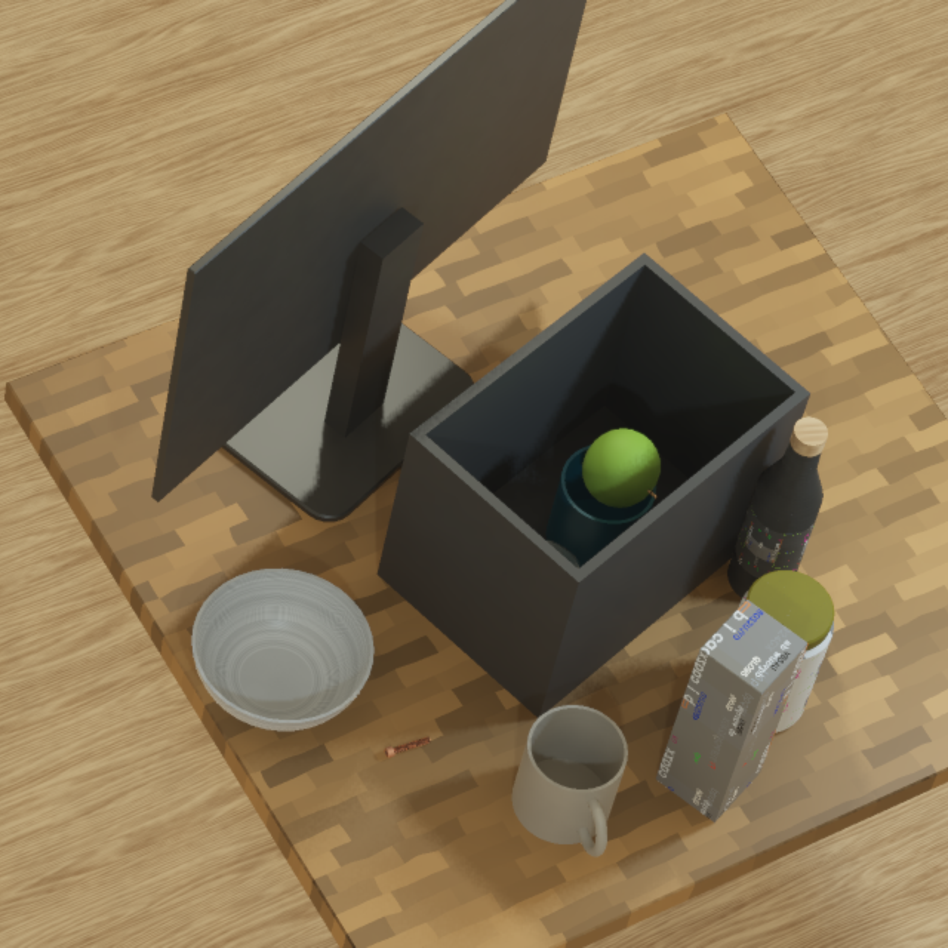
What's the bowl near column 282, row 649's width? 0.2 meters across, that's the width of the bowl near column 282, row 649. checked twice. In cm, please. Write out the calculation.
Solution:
Real size: about 20.0 cm (given)
Answer: 20.0 cm
